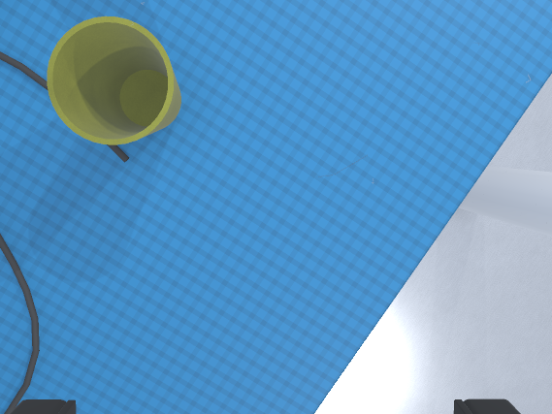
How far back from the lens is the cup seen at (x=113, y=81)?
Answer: 0.338m.
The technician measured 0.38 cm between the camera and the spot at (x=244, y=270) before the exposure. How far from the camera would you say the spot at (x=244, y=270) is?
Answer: I think there's been a mix-up: it looks like 0.38m, not 0.38 cm.
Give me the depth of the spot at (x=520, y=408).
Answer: 1.114m.
